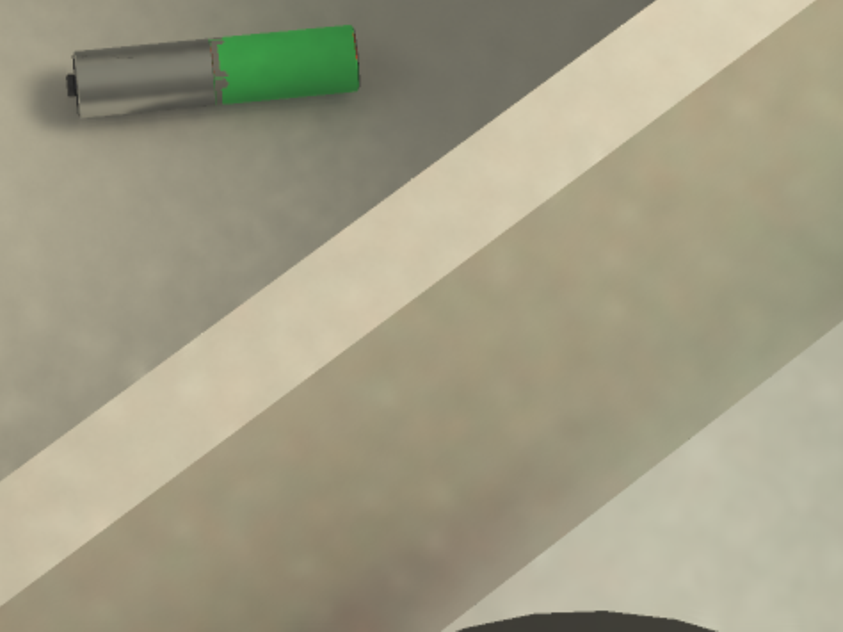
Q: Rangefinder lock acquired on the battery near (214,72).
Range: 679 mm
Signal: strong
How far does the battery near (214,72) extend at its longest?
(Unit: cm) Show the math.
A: Depth = 67.9 cm, as given
Endpoints: (68, 85), (358, 57)
Size in the image = sqrt((358 - 68)**2 + (85 - 57)**2) = 291 px
Focal length ~ 5110 px
Real size = depth * size in the image / focal length = 67.9 * 291 / 5110 = 3.9 cm
